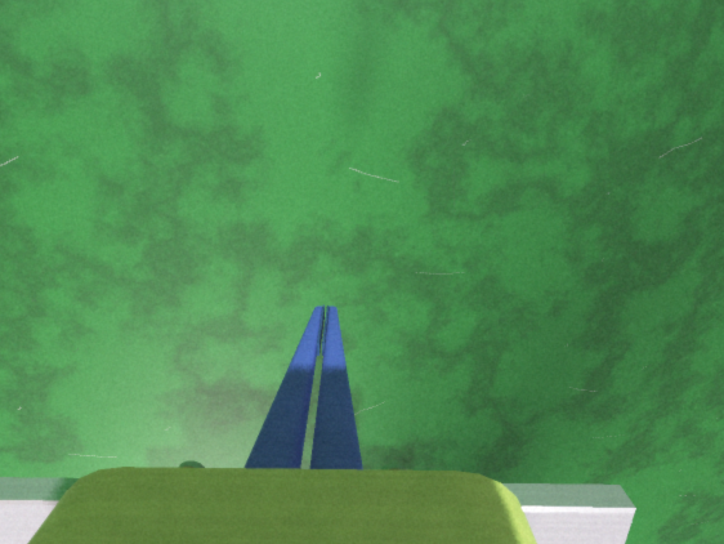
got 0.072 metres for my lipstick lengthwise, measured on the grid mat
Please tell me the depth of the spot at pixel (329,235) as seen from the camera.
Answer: 0.187 metres
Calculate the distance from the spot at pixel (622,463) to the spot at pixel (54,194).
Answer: 0.381 metres
